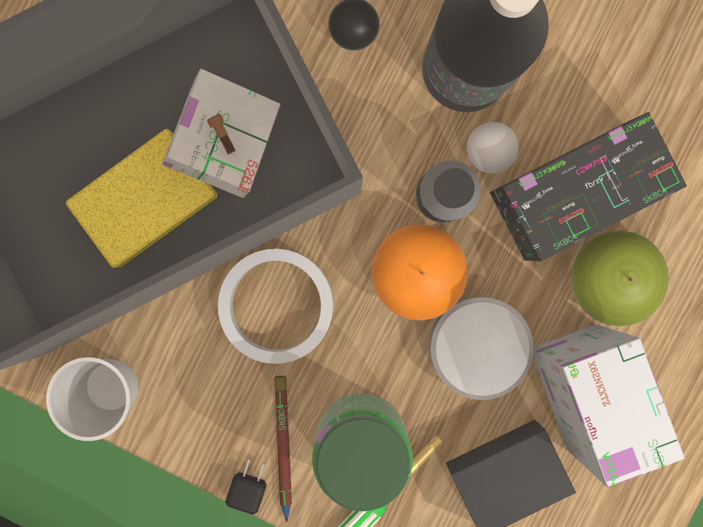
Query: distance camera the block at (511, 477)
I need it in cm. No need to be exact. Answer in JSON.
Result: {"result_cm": 93}
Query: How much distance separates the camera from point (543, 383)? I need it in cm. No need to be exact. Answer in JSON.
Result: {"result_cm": 98}
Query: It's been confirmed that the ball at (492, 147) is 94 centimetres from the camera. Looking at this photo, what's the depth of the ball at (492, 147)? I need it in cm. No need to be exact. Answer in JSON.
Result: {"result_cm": 94}
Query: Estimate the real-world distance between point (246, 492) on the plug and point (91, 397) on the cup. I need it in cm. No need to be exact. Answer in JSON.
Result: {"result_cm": 15}
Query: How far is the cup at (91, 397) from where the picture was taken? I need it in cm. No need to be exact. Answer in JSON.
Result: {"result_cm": 98}
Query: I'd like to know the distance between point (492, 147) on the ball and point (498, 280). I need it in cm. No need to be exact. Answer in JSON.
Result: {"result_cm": 12}
